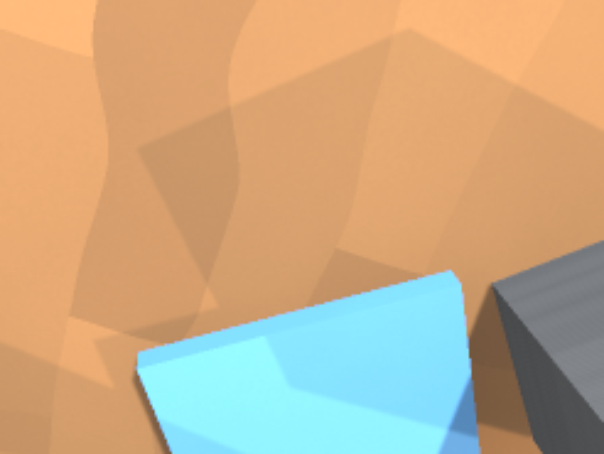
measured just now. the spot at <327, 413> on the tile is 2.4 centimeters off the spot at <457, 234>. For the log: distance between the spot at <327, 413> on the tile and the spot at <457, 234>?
2.4 centimeters.
